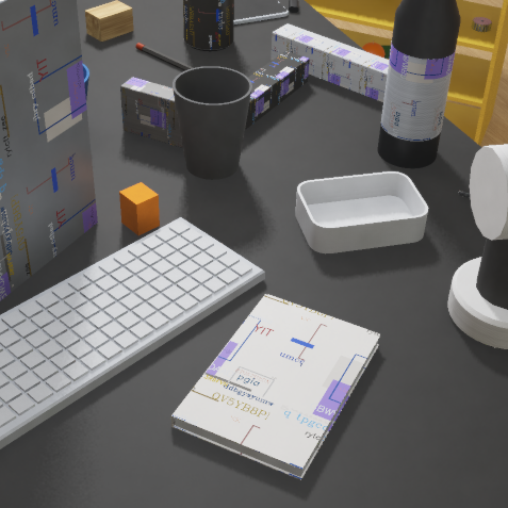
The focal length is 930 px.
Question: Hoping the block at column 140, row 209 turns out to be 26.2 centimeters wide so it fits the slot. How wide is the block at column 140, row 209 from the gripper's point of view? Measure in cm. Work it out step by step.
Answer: Depth ≈ 101.6 cm
Opposite edges: (120, 210), (157, 207)
Apparent size = √((157 − 120)² + (210 − 207)²) = 37 px
Actual size = depth × apparent size / focal length = 101.6 × 37 / 930 = 4.0 cm
